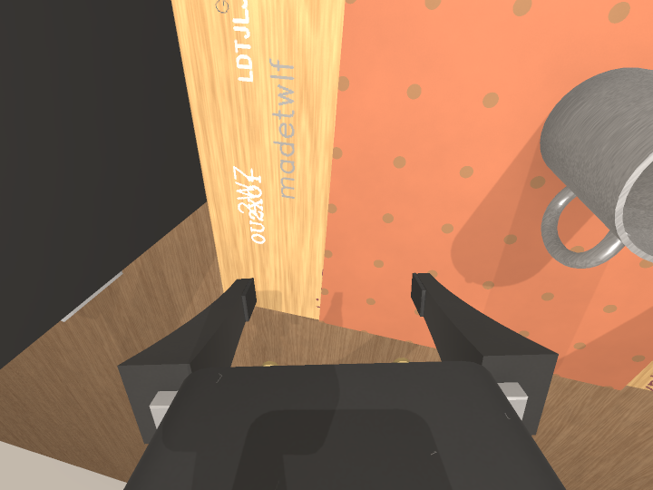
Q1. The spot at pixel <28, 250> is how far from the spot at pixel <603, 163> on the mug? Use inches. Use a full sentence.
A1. In the real scene, the spot at pixel <603, 163> on the mug and the spot at pixel <28, 250> are separated by 19.9 in, point to point.

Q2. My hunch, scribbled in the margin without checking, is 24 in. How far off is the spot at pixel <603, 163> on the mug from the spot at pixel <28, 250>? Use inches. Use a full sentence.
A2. From the spot at pixel <603, 163> on the mug to the spot at pixel <28, 250> it is 19.9 in.

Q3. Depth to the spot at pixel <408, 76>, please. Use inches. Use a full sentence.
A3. Measured from the camera, the spot at pixel <408, 76> is 9.4 in away.

